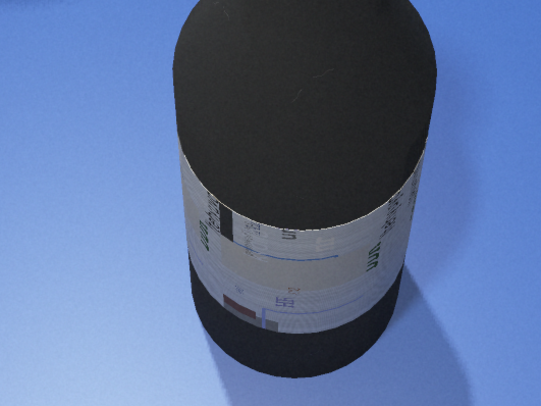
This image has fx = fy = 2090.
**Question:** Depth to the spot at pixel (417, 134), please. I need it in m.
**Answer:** 0.468

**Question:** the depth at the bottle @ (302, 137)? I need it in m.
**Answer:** 0.45

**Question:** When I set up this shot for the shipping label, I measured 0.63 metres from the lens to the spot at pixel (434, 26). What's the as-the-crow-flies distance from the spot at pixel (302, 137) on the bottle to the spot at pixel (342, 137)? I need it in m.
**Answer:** 0.009

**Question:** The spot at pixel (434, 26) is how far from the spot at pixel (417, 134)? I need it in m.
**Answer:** 0.169

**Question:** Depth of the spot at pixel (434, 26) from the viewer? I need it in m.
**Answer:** 0.63

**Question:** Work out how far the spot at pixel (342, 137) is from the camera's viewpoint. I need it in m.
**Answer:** 0.449

